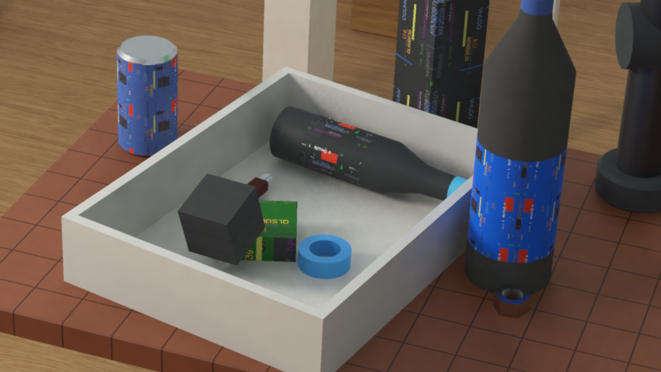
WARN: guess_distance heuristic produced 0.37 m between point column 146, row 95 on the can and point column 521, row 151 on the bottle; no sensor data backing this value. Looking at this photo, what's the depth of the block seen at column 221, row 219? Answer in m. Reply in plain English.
Roughly 1.77 m.
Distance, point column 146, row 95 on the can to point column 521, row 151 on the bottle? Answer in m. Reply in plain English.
Estimated: 0.46 m.
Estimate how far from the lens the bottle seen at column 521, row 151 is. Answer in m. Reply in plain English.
Around 1.74 m.
